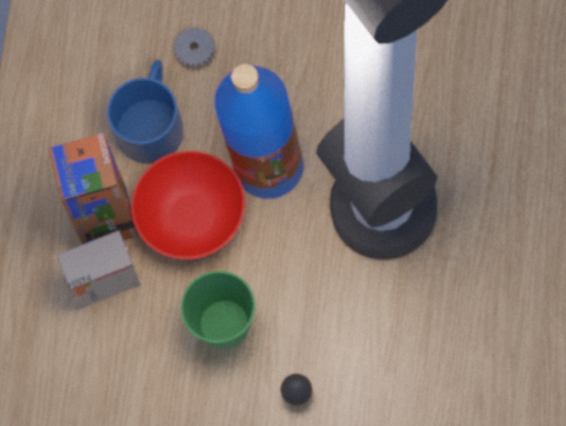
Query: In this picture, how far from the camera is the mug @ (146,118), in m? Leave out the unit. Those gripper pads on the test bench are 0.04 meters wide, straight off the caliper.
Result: 3.84
